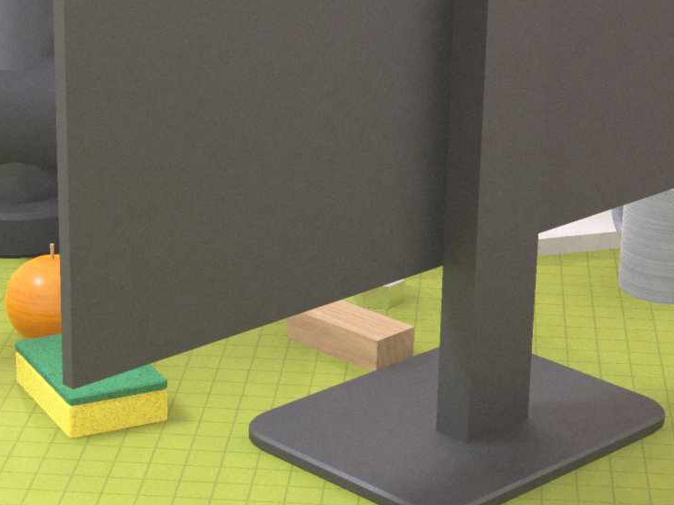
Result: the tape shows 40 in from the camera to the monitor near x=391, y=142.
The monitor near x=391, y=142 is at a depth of 40 in.
